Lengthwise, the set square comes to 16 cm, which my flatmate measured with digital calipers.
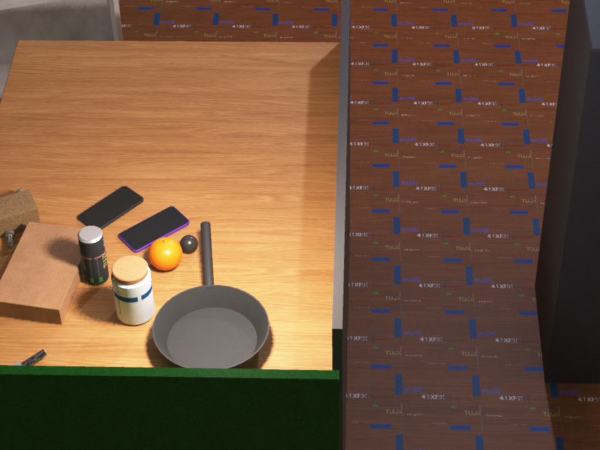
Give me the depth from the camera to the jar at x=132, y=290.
The depth is 311 cm.
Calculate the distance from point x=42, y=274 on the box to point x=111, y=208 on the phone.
27 cm or so.
